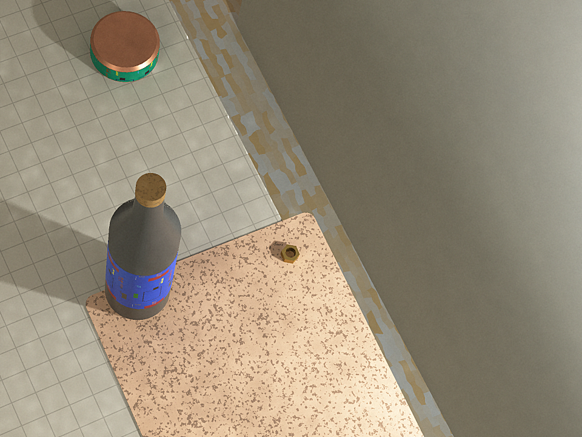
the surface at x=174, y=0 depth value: 2.85 m
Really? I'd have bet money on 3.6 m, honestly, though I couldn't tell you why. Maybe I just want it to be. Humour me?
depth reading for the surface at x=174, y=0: 2.85 m
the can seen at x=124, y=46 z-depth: 1.8 m
